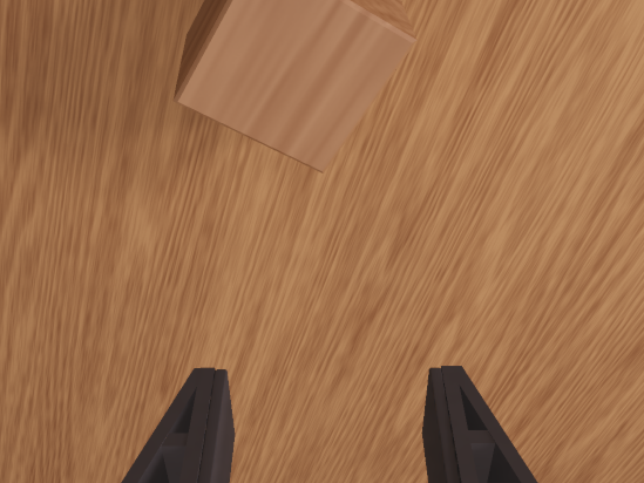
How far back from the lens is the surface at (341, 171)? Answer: The range from the camera to the surface at (341, 171) is 28.5 centimeters.
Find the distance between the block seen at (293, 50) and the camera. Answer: The range from the camera to the block seen at (293, 50) is 20.2 centimeters.
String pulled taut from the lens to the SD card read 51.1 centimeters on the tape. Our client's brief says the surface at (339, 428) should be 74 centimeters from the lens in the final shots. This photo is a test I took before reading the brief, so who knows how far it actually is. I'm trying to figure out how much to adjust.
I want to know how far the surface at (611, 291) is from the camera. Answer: Along the camera's viewing axis, the surface at (611, 291) is 33.3 centimeters out.
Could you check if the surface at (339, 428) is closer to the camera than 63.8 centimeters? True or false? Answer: True.
